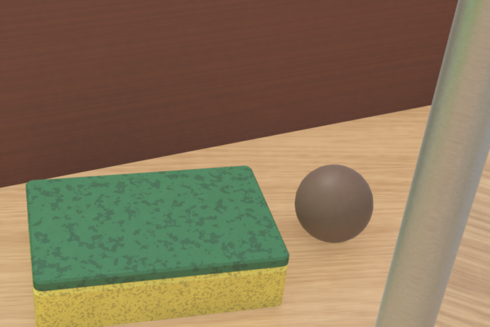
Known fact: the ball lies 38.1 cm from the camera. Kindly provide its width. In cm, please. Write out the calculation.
Distance = 38.1 cm (given)
Endpoints: (306, 175), (362, 231)
Size in pixels = √((362 - 306)² + (231 - 175)²) = 79 px
Focal length ≈ 850 px
Physical size = distance · size in pixels / focal length = 38.1 · 79 / 850 = 3.5 cm
